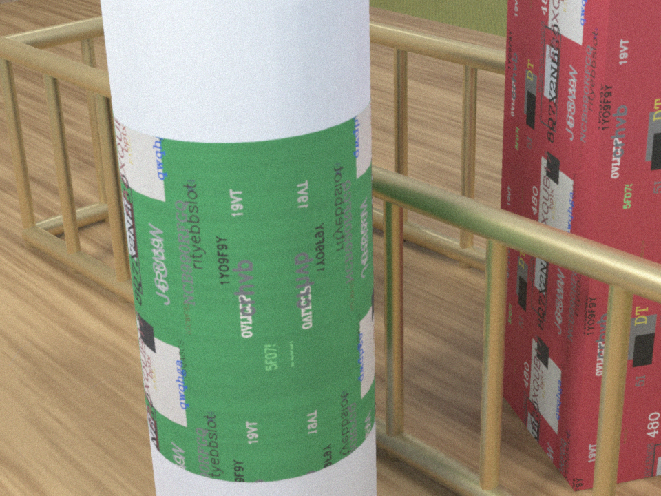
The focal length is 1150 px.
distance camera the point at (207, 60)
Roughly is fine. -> Roughly 12 inches from the viewpoint.
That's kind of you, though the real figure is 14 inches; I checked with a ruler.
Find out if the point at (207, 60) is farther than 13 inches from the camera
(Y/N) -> Y
